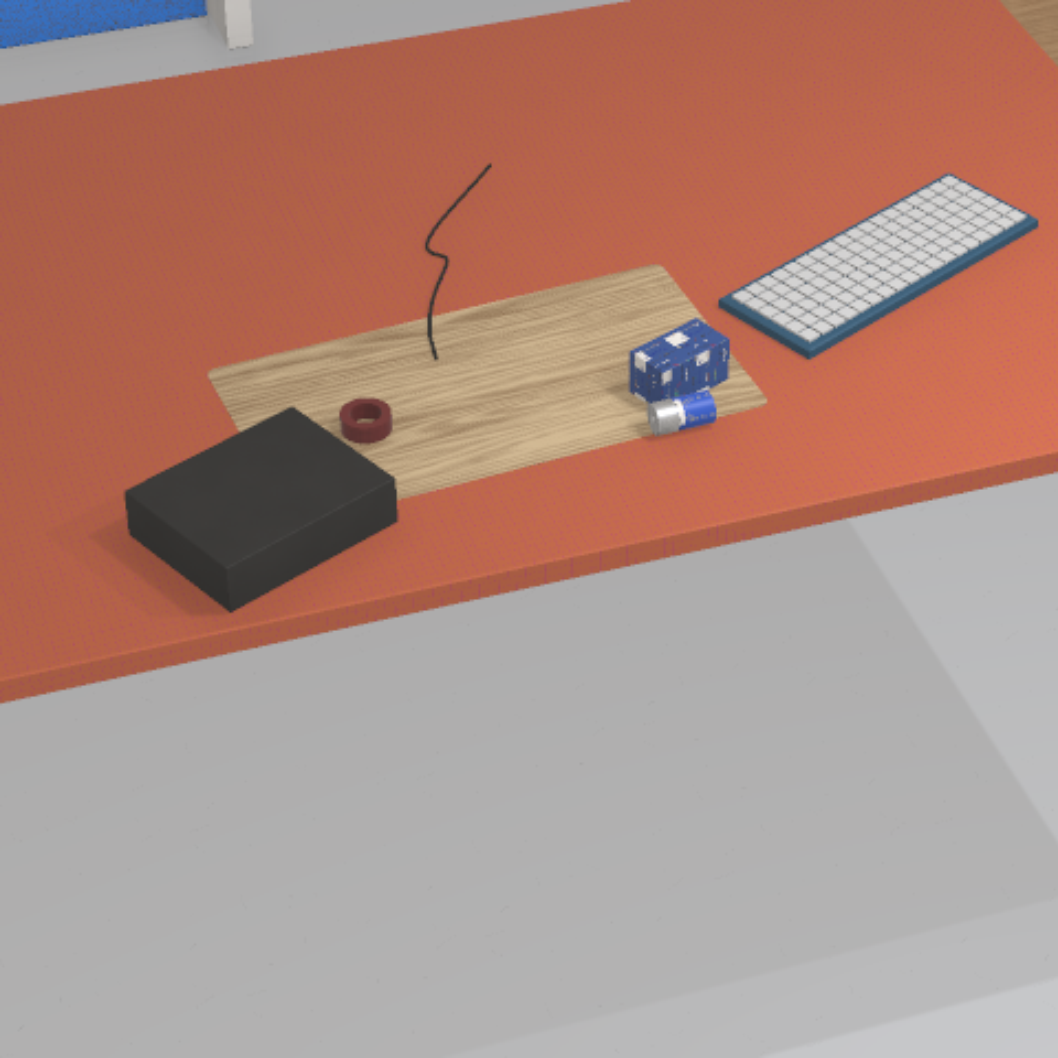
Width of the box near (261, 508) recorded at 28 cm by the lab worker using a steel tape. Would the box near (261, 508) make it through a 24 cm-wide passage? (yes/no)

no

